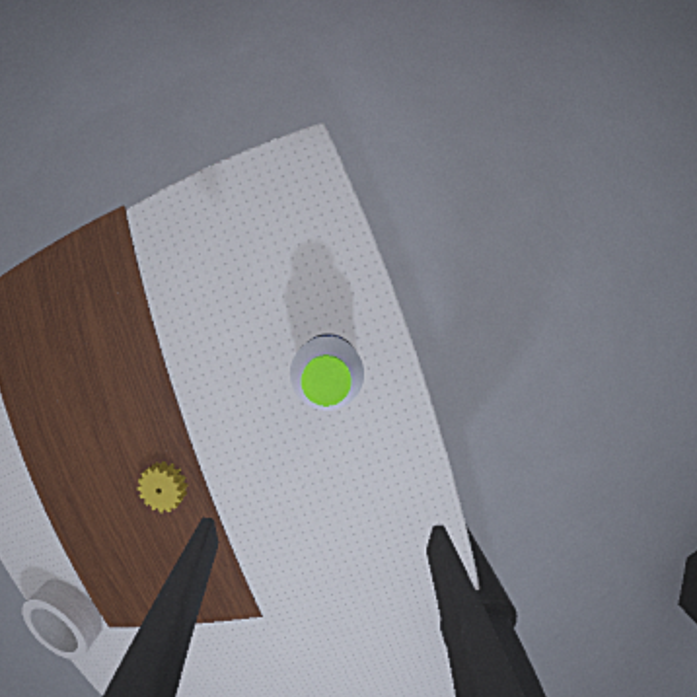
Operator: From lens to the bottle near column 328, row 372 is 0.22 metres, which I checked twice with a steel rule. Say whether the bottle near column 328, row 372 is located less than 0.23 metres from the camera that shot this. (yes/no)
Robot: yes
